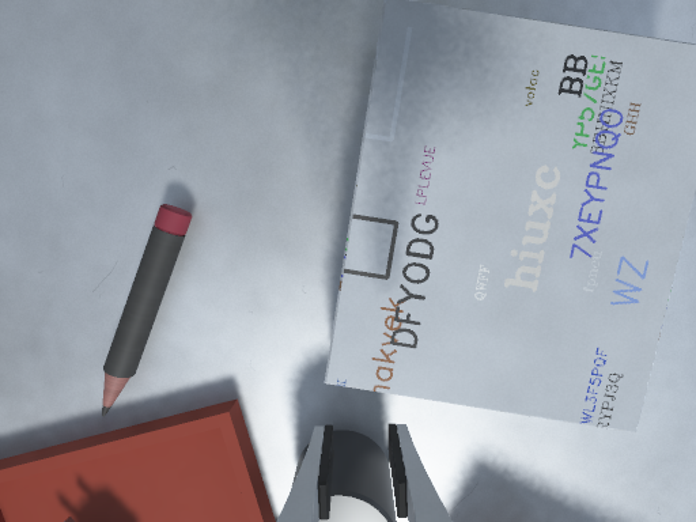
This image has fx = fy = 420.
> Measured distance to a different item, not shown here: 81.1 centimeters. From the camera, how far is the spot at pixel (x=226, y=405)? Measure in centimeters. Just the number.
19.3
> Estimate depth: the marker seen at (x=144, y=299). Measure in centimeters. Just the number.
18.1
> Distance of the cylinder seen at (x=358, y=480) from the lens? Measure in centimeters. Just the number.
16.2
